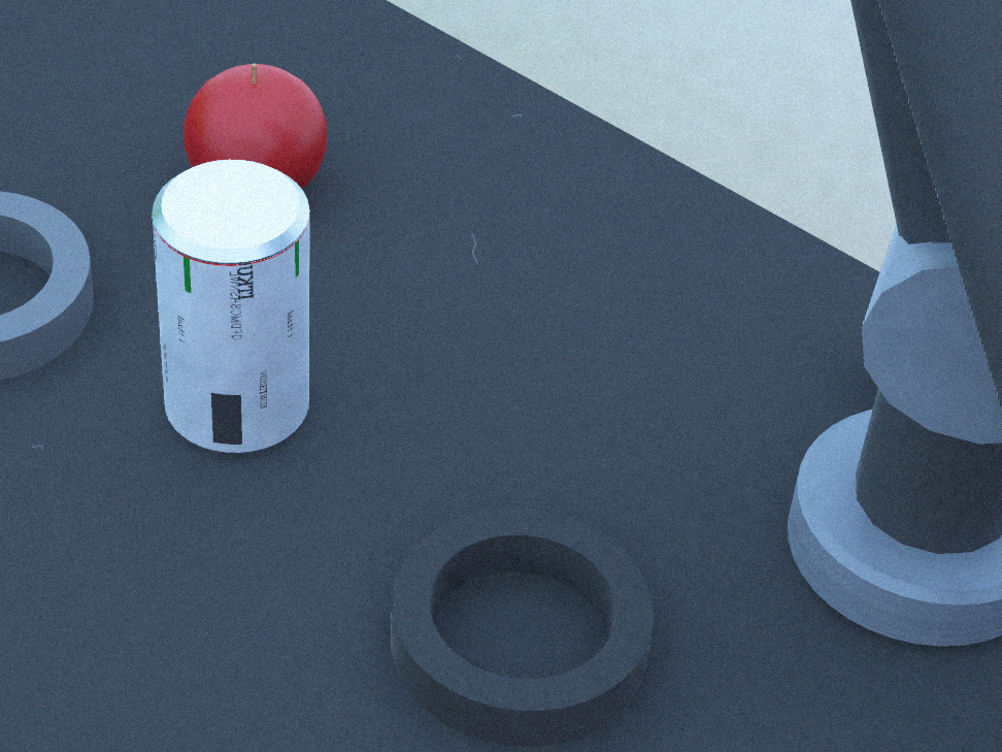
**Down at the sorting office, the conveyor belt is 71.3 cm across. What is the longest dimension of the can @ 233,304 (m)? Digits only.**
0.132

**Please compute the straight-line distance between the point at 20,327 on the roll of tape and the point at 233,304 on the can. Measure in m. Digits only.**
0.137

